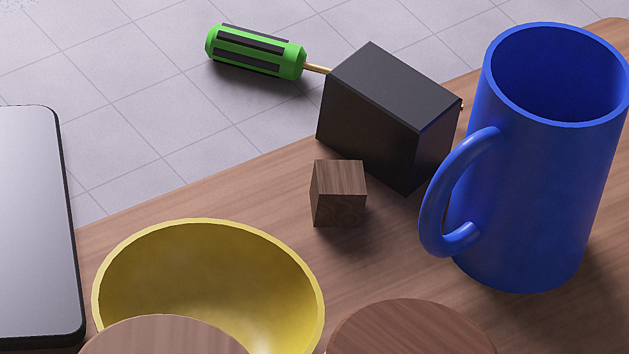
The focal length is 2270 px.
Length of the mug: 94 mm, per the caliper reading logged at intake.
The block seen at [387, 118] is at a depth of 786 mm.
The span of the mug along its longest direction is 94 mm.
